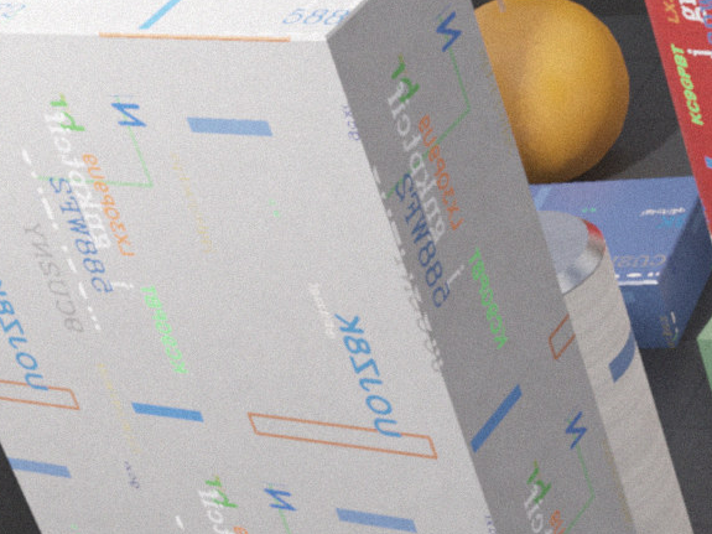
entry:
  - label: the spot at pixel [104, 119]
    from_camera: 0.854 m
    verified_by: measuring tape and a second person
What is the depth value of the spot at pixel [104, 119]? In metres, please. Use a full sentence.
The spot at pixel [104, 119] has a depth from the camera of 0.854 m.
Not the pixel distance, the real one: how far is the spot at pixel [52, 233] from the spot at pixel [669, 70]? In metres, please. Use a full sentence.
In the real scene, the spot at pixel [52, 233] and the spot at pixel [669, 70] are separated by 0.348 m, point to point.
